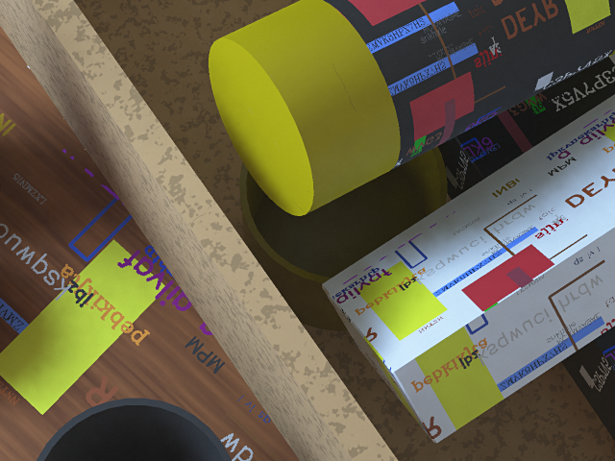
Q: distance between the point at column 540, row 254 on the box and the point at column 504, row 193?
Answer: 57 mm
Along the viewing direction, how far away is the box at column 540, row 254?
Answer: 687 mm
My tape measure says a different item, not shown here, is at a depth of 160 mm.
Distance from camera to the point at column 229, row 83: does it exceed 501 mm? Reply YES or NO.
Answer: YES
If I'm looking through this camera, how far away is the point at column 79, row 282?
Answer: 854 mm
